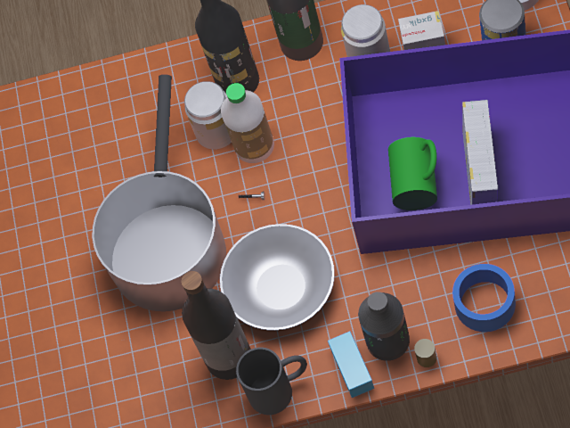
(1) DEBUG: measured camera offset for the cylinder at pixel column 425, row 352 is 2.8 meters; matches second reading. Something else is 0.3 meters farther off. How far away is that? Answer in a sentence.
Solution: It works out to 3.1 meters.
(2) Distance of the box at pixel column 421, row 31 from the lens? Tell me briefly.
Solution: Depth: 3.01 meters.
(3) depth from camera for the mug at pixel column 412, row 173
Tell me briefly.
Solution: 2.9 meters from the camera.
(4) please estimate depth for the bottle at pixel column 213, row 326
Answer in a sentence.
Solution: The camera is 2.7 meters from the bottle at pixel column 213, row 326.
